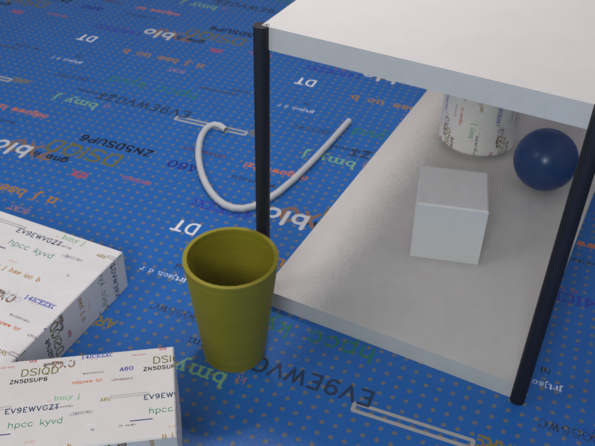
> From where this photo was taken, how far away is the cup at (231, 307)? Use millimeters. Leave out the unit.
525
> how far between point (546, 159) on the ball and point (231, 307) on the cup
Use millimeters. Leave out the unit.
344
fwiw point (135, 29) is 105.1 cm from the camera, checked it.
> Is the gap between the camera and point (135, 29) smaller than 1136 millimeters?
Yes
